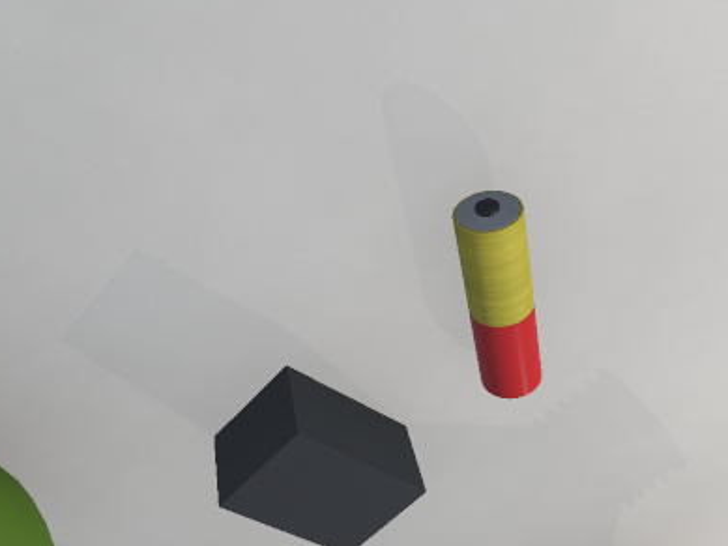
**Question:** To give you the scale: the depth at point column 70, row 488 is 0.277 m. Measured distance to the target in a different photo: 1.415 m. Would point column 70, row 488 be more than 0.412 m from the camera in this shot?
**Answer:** Nope.

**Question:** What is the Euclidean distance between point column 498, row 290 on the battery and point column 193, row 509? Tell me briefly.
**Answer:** Straight line: 0.139 m.

